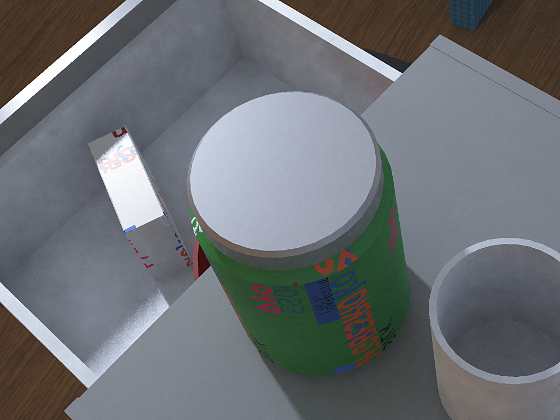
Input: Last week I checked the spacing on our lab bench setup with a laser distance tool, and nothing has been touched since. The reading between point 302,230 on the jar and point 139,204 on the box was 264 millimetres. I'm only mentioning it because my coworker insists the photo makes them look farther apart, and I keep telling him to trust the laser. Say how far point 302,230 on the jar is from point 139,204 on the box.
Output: 264 millimetres
